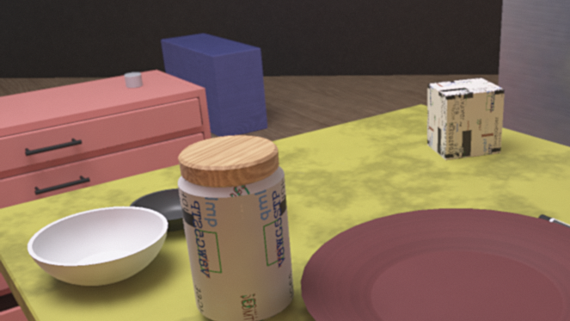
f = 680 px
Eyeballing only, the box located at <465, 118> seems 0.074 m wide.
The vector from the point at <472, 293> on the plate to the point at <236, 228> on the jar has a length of 0.185 m.
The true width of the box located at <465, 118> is 0.088 m.
